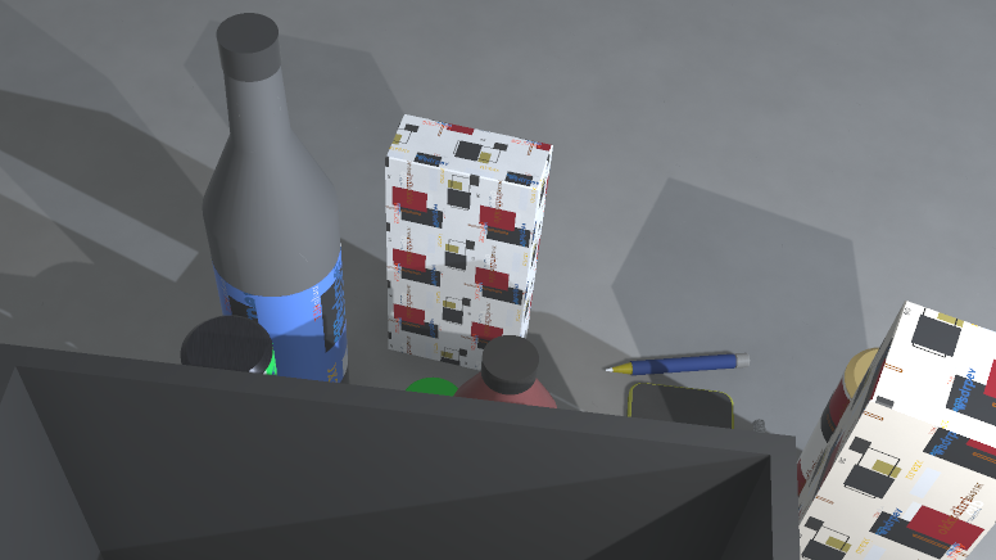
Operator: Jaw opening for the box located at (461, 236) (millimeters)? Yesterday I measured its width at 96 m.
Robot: About 96 millimeters, going by the photo. Is 96 m a typo?
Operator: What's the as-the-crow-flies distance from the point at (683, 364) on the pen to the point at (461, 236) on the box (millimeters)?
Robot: Approximately 201 millimeters
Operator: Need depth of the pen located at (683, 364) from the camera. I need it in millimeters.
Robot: Approximately 842 millimeters
